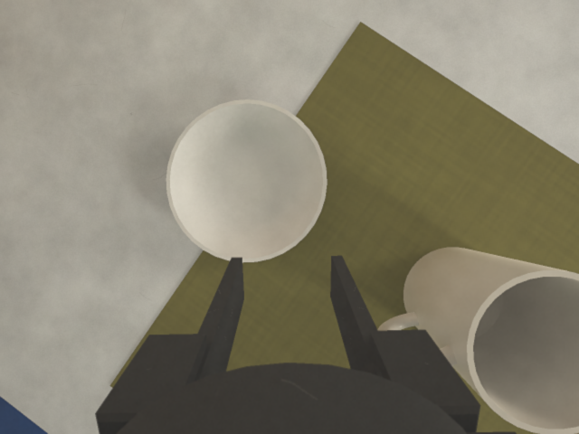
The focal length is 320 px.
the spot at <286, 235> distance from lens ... 25.2 cm
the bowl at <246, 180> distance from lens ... 26.6 cm
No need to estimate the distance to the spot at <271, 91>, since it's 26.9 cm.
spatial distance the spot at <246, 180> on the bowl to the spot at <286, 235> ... 5.8 cm
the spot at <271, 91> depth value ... 26.9 cm
